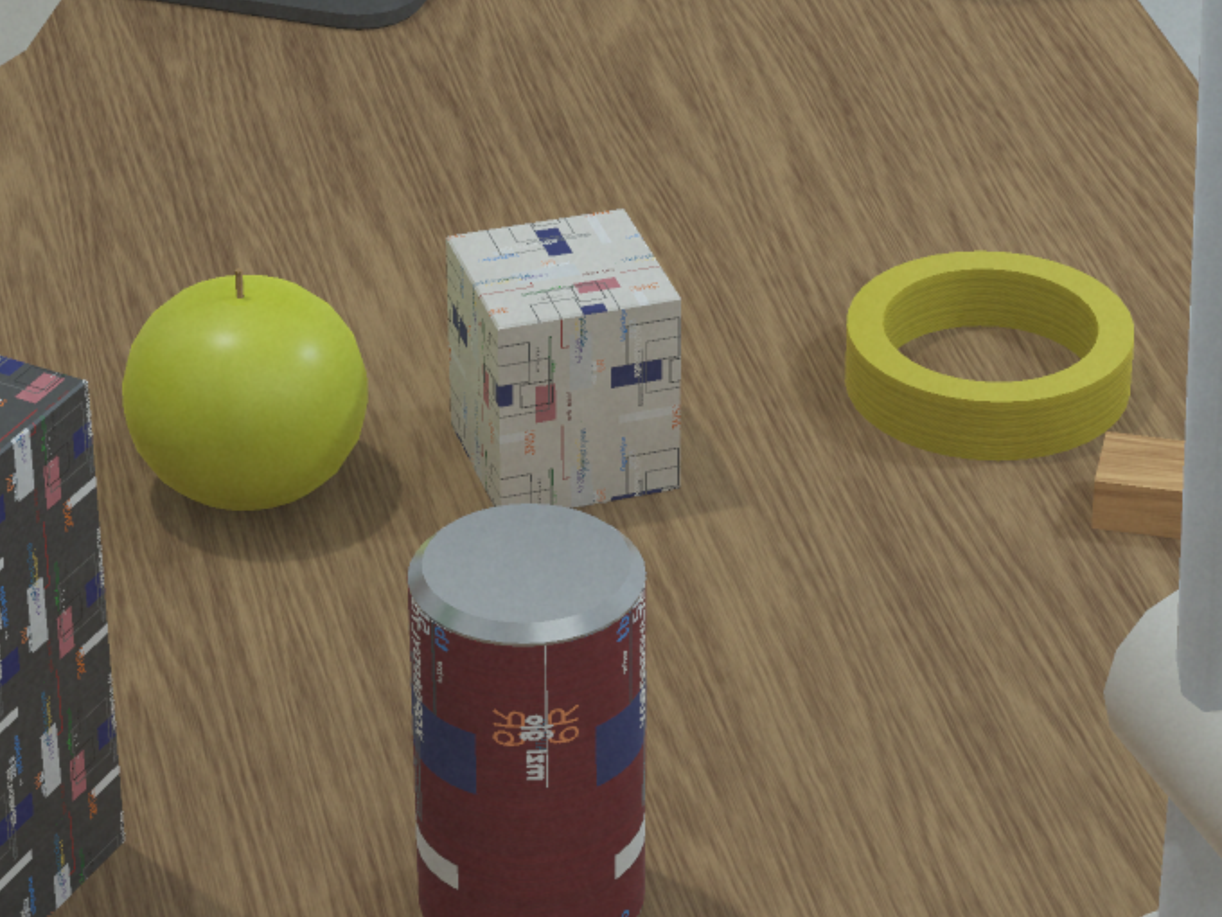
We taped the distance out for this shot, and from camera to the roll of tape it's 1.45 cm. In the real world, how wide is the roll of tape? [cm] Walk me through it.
1.45 cm can't be right, so I'll go by the picture.
Distance from the camera ≈ 144.7 cm
Edges: (847, 356), (1131, 356)
Size in the image = 1131 − 847 = 284 px
Focal length ≈ 4180 px
Physical size = distance from the camera × size in the image ÷ focal length = 144.7 × 284 ÷ 4180 = 9.8 cm
